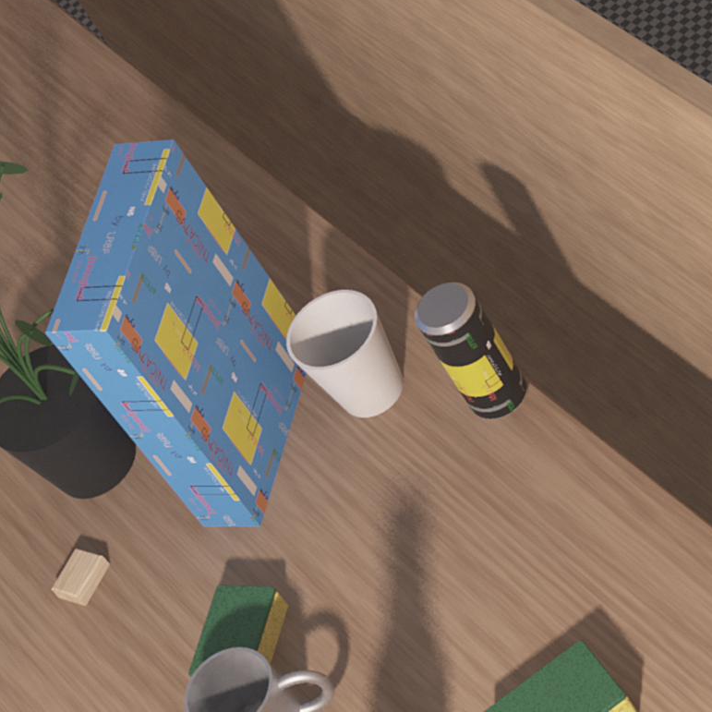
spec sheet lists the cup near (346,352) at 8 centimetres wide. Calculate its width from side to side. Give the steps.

True size ≈ 8.0 cm (as stated)
There's nothing to calculate: the width is 8.0 cm.
